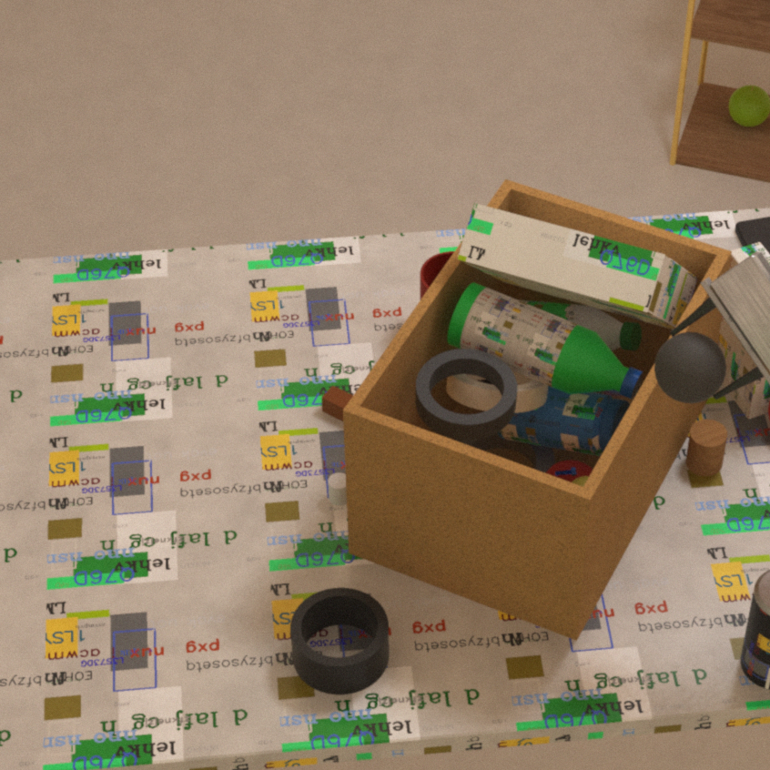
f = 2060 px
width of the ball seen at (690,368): 0.07 meters
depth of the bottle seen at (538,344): 2.09 meters
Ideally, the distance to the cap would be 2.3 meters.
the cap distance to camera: 2.18 meters
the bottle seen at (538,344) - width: 0.07 meters
